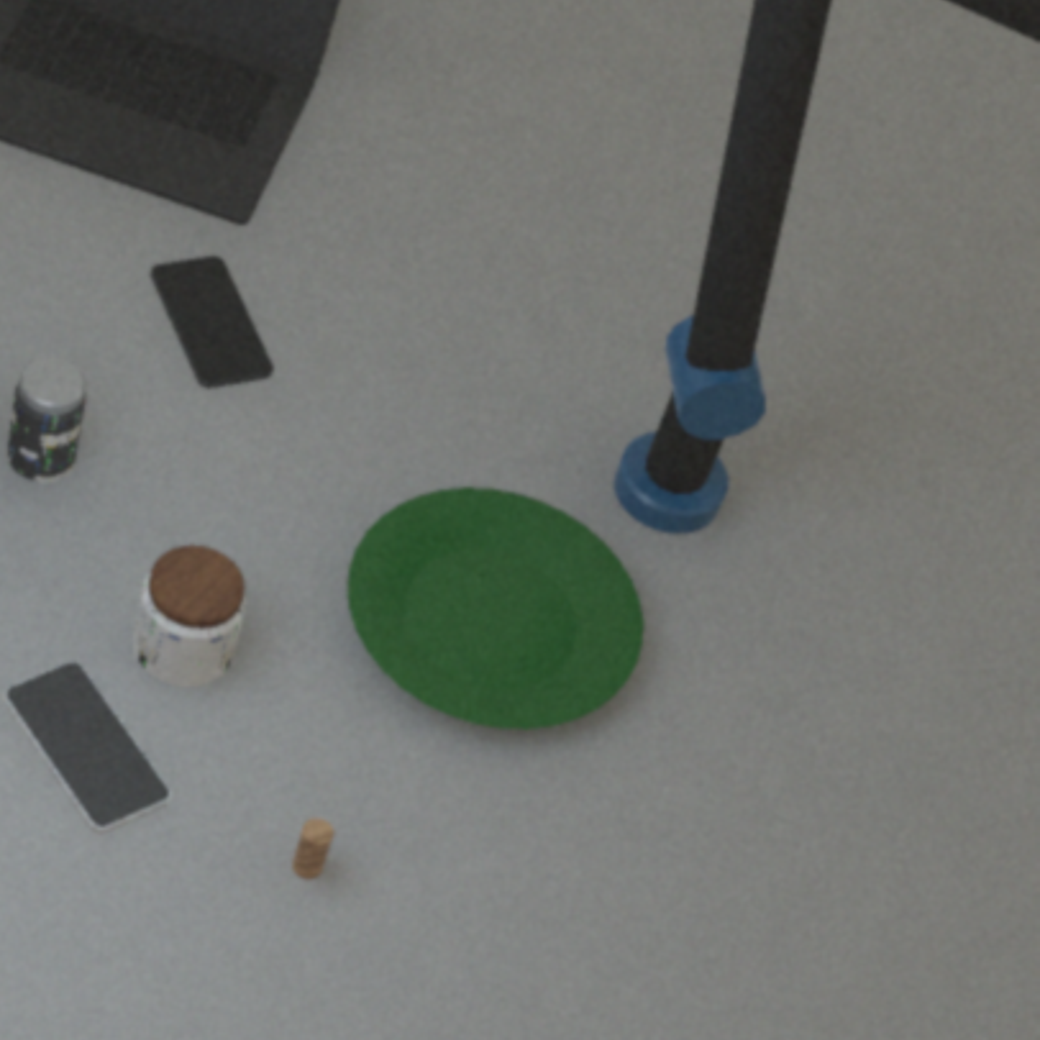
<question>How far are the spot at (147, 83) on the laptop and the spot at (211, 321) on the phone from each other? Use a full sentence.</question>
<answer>Measured point to point, the spot at (147, 83) on the laptop and the spot at (211, 321) on the phone are 0.31 metres apart.</answer>
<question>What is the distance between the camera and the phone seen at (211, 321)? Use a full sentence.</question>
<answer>The depth of the phone seen at (211, 321) is 2.86 metres.</answer>
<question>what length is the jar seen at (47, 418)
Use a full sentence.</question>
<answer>The longest visible dimension of the jar seen at (47, 418) is 0.11 metres.</answer>
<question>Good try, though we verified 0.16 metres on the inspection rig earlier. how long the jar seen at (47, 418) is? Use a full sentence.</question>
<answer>The overall length of the jar seen at (47, 418) works out to 0.16 metres.</answer>
